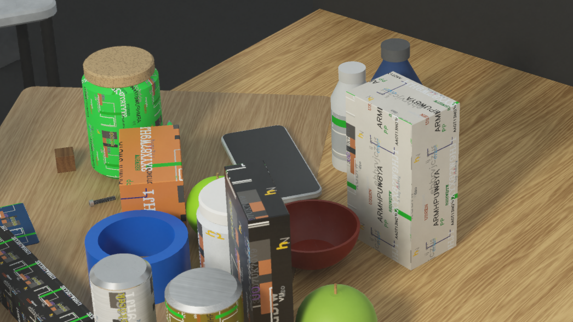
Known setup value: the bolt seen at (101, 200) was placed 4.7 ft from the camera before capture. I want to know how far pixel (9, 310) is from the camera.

4.2 ft.

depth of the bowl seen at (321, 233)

That's 4.5 ft.

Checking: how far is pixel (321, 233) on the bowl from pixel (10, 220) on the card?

It comes to 1 ft.

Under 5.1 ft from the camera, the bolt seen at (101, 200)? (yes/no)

Yes

